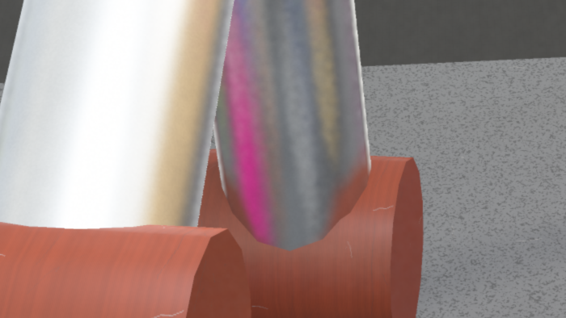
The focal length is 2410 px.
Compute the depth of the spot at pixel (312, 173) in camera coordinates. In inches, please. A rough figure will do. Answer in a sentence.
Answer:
The camera is separated from the spot at pixel (312, 173) by 42 inches.
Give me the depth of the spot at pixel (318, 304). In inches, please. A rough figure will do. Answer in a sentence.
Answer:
In camera coordinates, the spot at pixel (318, 304) has a depth of 43 inches.
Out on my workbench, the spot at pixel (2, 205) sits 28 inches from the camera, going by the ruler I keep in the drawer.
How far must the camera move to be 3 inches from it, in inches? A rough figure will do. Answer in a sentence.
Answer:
That would be 25 inches.
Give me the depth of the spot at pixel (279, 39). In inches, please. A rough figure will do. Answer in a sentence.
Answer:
Relative to the camera, the spot at pixel (279, 39) sits at a depth of 40 inches.
